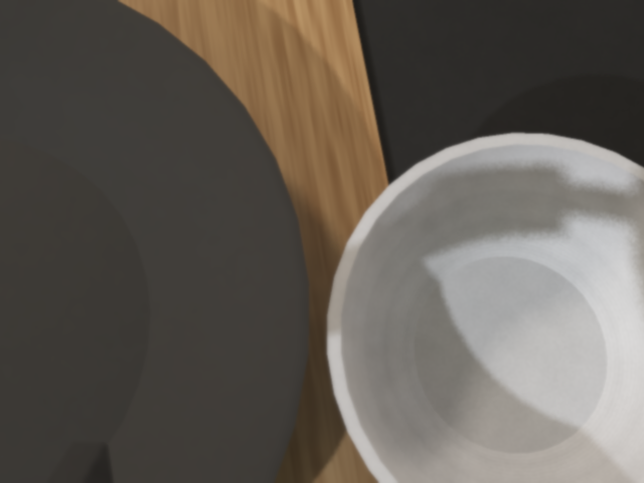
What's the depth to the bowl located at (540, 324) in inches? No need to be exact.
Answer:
Around 7in.
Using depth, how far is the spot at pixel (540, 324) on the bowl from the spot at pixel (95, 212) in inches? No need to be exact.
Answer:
Around 5in.
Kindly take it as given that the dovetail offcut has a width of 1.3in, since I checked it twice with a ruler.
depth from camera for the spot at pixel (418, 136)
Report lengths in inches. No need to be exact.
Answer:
Around 8in.
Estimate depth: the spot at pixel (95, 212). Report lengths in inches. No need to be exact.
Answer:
Around 8in.
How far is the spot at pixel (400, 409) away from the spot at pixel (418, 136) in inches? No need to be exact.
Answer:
Around 3in.
